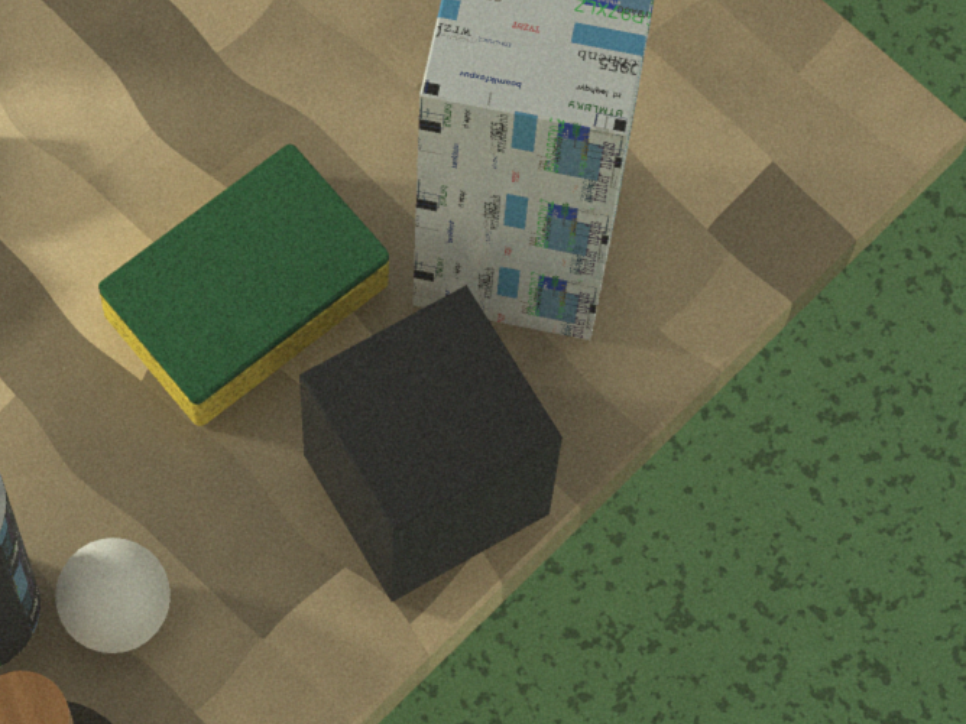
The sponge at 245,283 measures 68mm across.
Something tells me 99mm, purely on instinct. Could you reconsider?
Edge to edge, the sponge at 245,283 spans 68mm.
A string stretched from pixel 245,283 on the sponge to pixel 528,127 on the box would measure 187mm.
